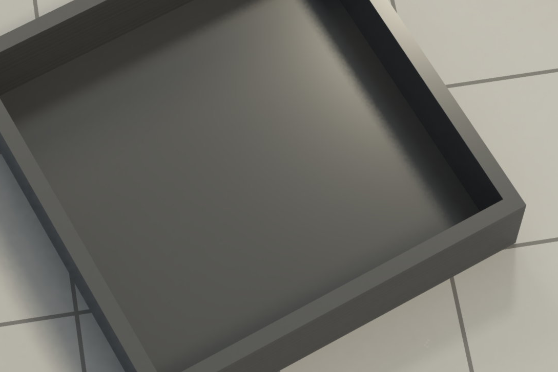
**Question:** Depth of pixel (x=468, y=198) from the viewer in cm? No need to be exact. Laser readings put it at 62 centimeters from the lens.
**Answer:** That's 62 centimeters.

